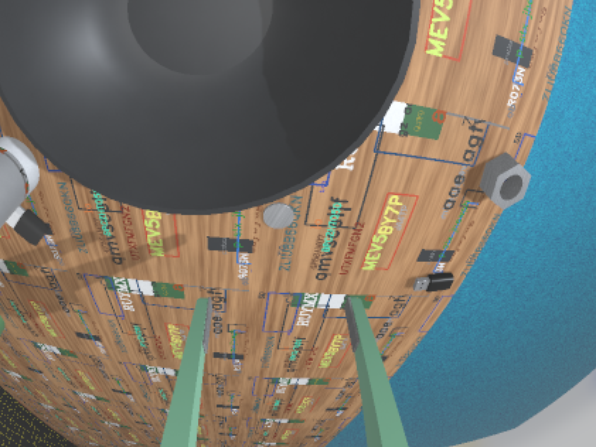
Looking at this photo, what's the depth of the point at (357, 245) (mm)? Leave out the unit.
243
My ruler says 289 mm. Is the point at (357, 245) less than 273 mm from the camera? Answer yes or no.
no
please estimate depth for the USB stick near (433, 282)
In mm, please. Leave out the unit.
313
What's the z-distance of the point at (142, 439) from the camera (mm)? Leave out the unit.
709
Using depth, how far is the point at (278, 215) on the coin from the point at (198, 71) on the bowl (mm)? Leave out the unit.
124
